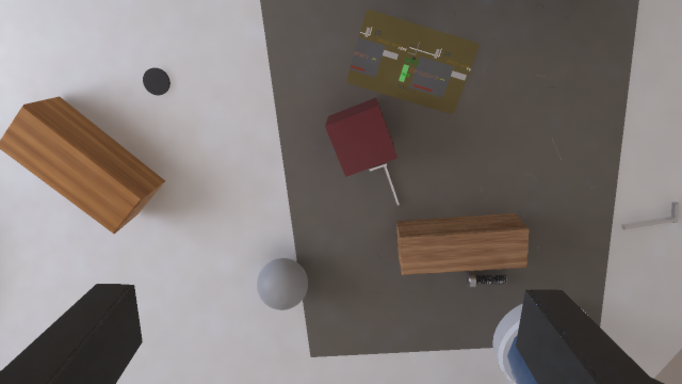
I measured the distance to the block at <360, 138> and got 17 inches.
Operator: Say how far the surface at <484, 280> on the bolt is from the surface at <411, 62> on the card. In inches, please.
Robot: 10.4 inches.
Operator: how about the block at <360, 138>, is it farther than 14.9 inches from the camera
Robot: Yes.
